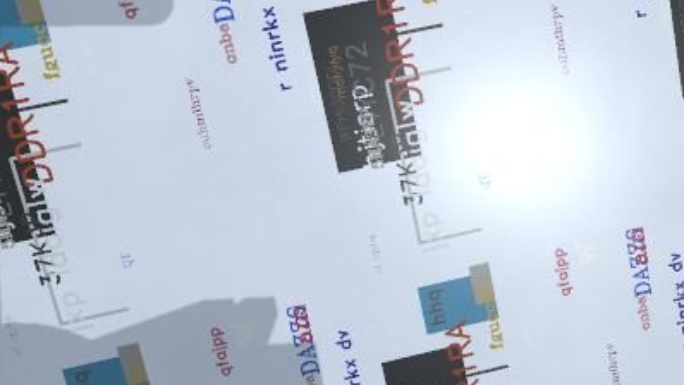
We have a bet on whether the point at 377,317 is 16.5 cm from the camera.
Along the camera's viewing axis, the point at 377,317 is 20.9 cm out.
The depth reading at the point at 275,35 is 19.7 cm.
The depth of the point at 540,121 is 20.1 cm.
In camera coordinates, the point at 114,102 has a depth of 20 cm.
